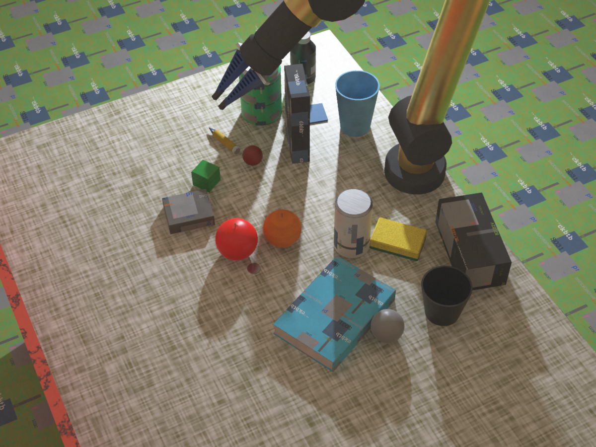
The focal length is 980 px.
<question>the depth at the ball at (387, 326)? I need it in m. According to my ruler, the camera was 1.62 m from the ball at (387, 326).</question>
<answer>1.62 m</answer>
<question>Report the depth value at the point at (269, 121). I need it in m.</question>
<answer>1.99 m</answer>
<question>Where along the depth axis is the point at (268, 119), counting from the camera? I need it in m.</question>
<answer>1.98 m</answer>
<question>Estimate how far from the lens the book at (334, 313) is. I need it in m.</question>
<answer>1.66 m</answer>
